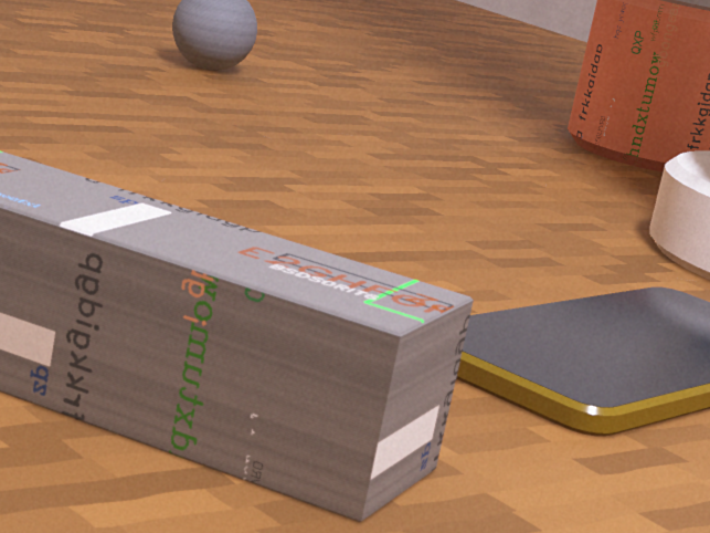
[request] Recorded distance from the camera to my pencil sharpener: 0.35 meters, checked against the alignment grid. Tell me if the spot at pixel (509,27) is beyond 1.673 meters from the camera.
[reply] no
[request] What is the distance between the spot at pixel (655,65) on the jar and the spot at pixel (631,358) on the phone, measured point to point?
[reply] 0.375 meters
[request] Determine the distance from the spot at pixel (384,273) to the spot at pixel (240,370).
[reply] 0.046 meters
